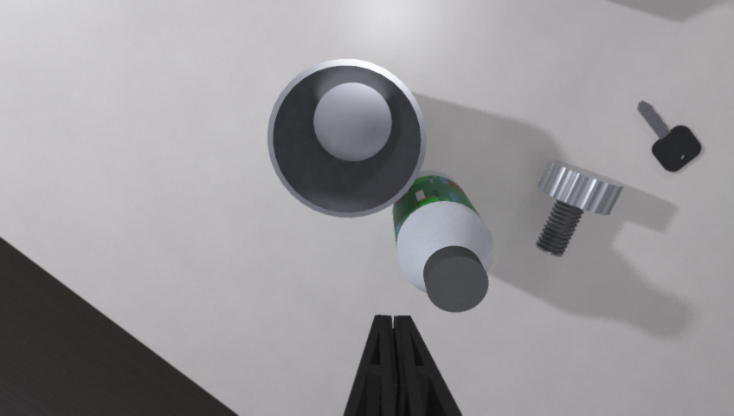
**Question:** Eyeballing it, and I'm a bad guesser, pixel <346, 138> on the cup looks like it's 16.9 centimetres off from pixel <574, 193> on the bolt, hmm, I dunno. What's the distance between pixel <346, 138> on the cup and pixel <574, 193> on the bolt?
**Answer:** About 15.1 centimetres

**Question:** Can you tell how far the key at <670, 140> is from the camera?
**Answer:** About 31.6 centimetres

